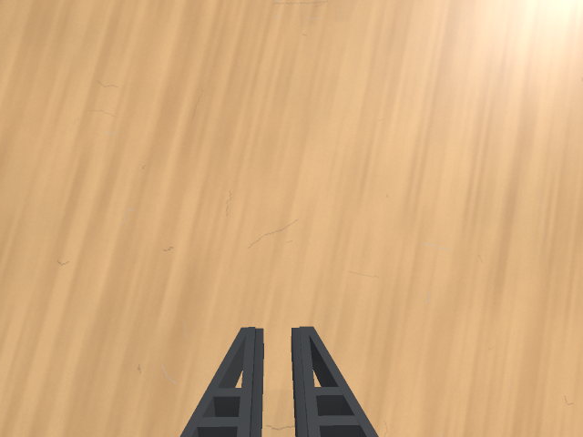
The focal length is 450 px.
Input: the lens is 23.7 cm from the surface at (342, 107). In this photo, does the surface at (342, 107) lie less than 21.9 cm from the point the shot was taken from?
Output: no
